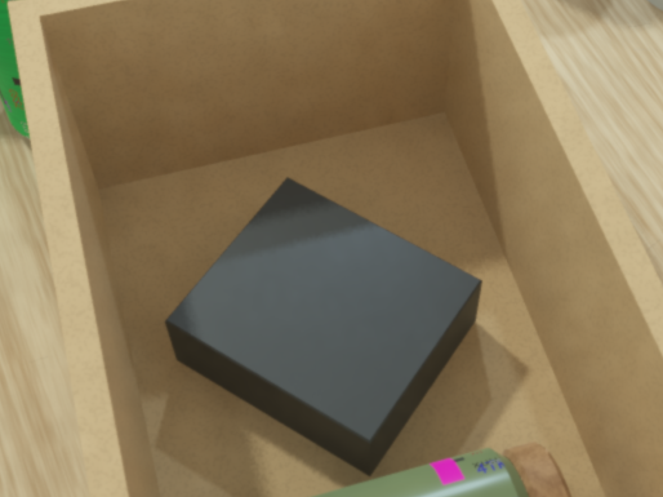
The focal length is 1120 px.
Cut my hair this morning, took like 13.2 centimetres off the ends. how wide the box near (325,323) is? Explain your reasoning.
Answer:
Distance: about 48.3 cm
Edges: (221, 255), (432, 382)
Size in pixels = sqrt((432 - 221)^2 + (382 - 255)^2) = 246 px
Physical size = distance * size in pixels / focal length = 48.3 * 246 / 1120 = 10.6 cm
